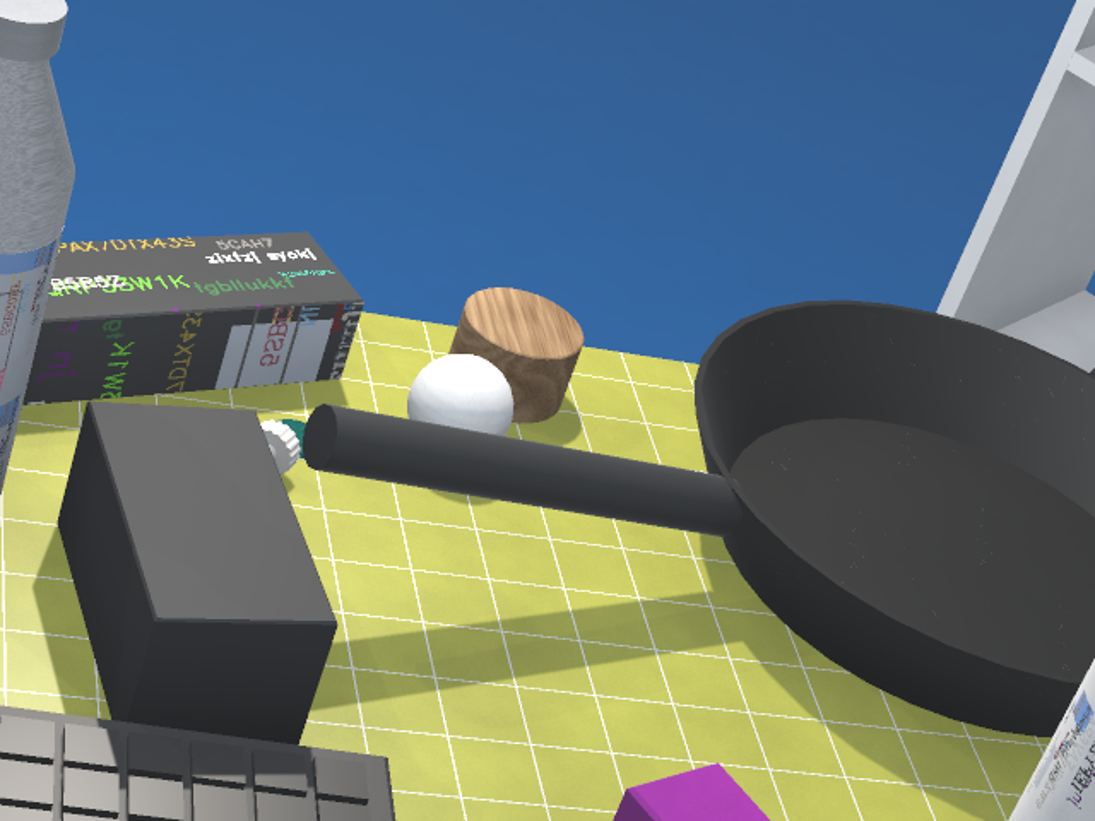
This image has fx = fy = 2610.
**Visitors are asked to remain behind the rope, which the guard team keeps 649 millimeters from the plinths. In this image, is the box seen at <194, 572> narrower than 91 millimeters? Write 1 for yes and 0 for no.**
1

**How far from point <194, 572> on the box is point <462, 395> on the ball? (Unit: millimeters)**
187 millimeters

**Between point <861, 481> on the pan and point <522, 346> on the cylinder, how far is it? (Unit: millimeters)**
153 millimeters

